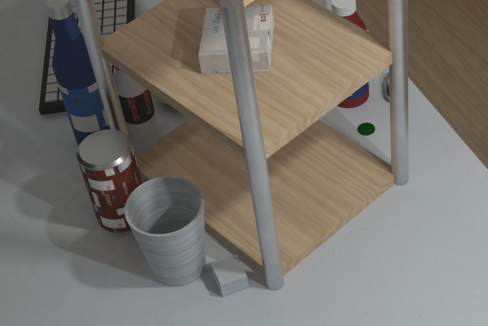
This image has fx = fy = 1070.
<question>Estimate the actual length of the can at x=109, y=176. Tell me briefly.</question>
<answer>13.2 cm.</answer>
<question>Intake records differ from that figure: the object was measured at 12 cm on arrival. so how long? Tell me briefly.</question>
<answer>12 cm.</answer>
